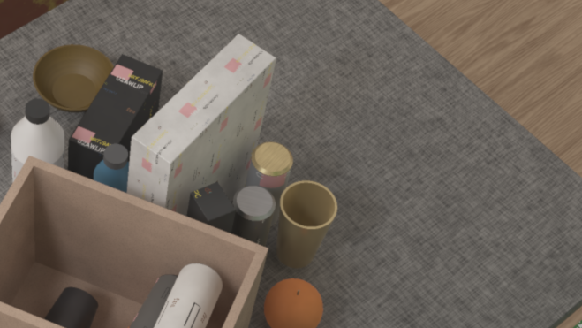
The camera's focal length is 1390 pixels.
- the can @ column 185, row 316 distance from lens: 1.54 m
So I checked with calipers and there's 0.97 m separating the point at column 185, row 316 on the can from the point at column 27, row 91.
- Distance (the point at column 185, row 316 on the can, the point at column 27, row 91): 0.97 m
